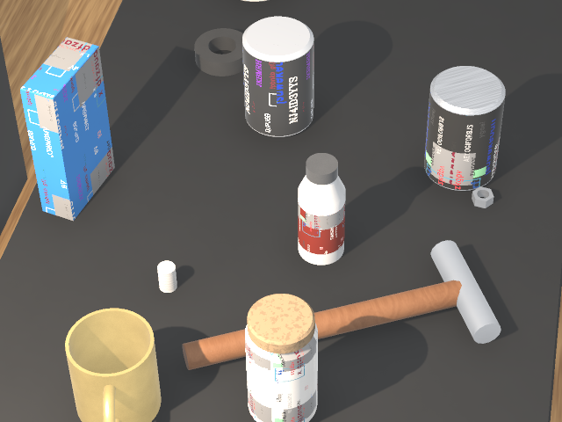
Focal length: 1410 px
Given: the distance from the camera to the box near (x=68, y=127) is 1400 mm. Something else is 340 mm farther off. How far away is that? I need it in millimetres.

1740 mm

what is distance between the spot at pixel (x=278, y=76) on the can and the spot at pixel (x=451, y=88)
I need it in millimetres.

around 186 mm

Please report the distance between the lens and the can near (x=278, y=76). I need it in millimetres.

around 1492 mm

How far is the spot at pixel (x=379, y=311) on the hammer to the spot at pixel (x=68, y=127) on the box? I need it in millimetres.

around 357 mm

